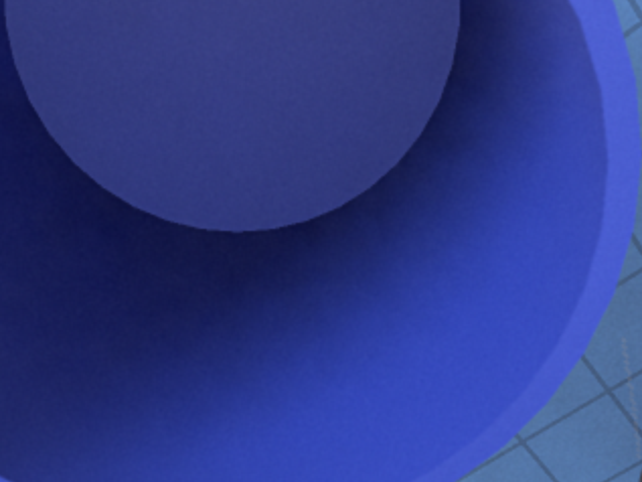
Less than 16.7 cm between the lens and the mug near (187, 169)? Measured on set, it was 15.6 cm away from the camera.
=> yes
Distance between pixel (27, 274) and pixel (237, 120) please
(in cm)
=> 4.6
